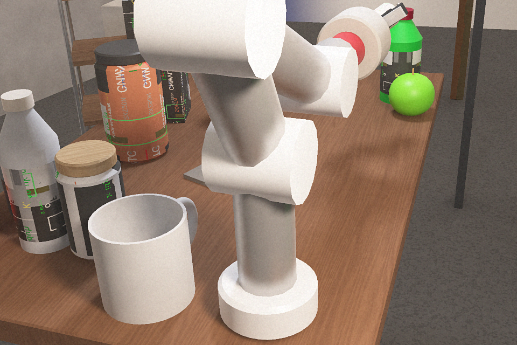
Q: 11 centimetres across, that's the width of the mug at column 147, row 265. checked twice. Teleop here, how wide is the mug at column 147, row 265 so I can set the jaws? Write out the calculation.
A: Physical span = 11.0 cm, as given
There's nothing to calculate: the width is 11.0 cm.
